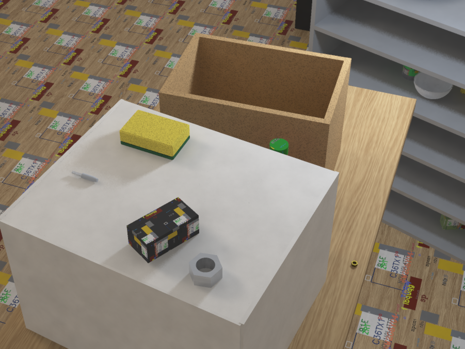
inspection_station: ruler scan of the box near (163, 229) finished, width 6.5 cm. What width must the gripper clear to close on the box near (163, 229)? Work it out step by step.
Real span ≈ 6.5 cm (your figure)
No estimate is needed, so the answer is 6.5 cm.
